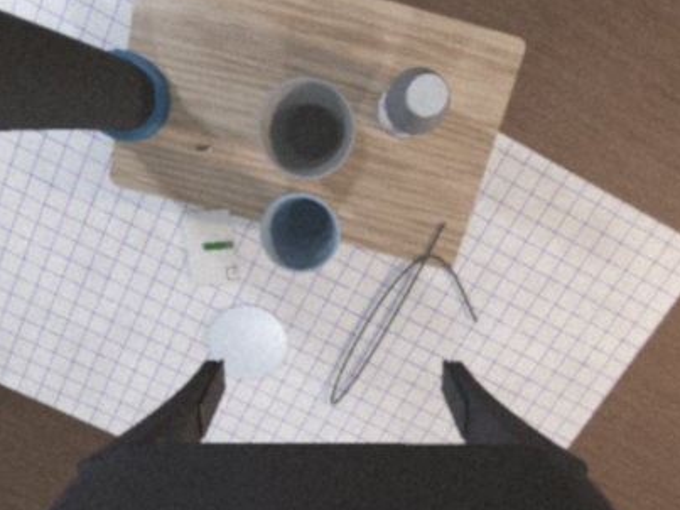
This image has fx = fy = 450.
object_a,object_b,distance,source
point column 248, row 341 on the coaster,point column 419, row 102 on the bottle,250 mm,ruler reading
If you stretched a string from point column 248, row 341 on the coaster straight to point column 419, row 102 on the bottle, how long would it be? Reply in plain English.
The segment joining point column 248, row 341 on the coaster and point column 419, row 102 on the bottle has a length of 250 mm.
